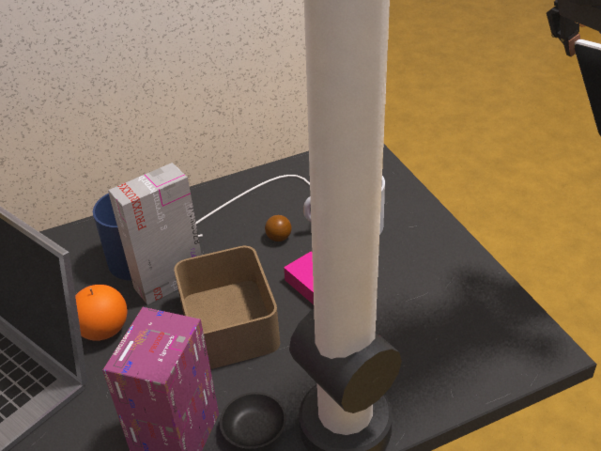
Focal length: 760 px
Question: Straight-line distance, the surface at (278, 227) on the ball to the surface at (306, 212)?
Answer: 4.7 centimeters.

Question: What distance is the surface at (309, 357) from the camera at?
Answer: 79.1 centimeters.

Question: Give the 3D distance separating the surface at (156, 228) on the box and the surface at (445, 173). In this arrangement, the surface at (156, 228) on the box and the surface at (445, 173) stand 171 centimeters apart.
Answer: 171 centimeters.

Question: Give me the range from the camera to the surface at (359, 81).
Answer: 56.4 centimeters.

